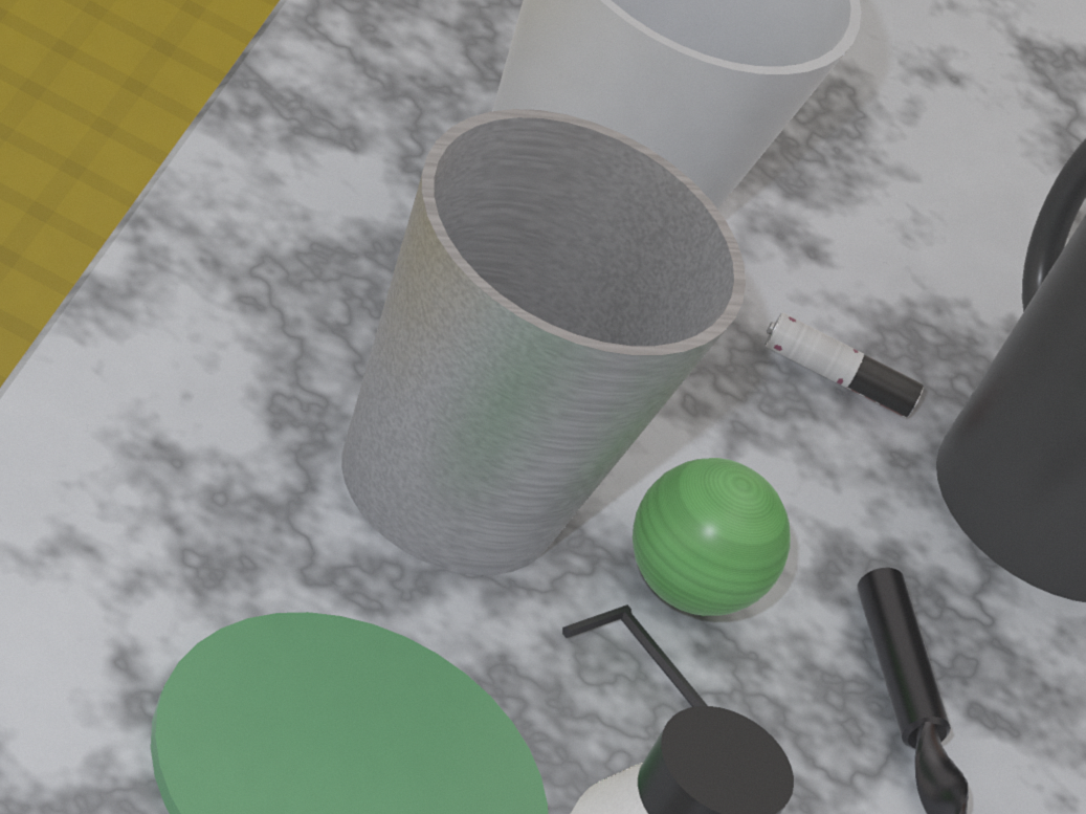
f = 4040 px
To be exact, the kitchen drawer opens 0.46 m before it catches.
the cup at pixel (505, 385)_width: 0.073 m.
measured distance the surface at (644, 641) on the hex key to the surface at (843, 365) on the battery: 0.133 m.
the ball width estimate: 0.039 m.
